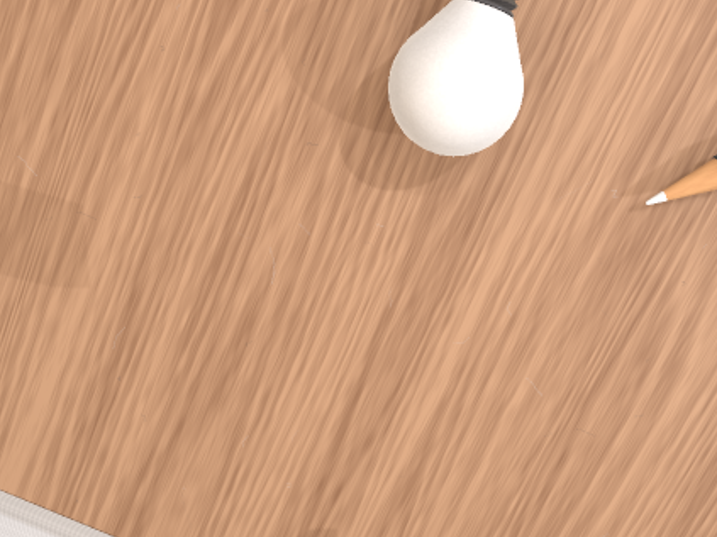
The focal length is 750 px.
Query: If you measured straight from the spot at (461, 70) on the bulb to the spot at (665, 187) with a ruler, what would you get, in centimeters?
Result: Roughly 8.1 centimeters.
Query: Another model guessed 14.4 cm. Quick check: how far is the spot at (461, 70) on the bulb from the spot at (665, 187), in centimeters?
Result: Roughly 8.1 centimeters.
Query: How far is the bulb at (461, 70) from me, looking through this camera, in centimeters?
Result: Roughly 18.7 centimeters.
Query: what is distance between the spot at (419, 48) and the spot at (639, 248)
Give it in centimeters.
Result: Roughly 9.4 centimeters.
